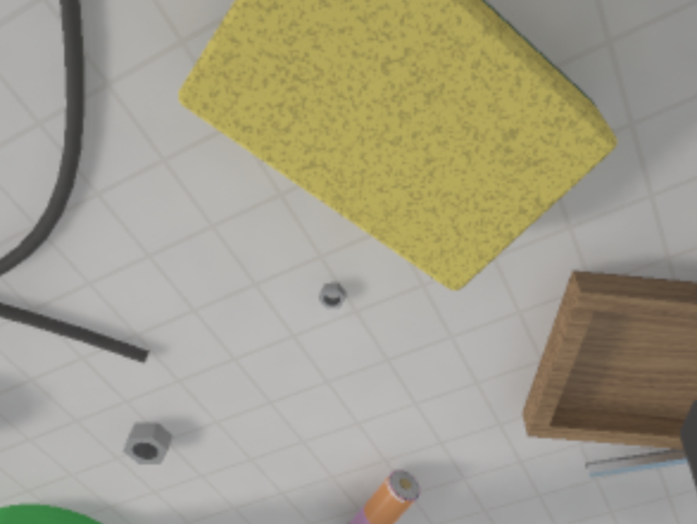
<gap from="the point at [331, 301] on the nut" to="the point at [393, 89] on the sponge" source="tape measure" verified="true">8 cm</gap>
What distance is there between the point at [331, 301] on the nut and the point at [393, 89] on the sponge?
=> 8 cm.
